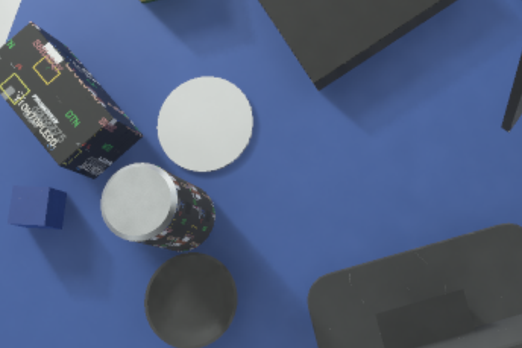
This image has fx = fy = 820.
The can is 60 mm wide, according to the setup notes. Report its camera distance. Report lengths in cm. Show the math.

Actual span = 6.0 cm, as given
Edges: (149, 243), (167, 173)
Span in the image = sqrt((167 - 149)^2 + (243 - 173)^2) = 72 px
Depth = focal length * actual span / span in the image = 820 * 6.0 / 72 = 68.3 cm
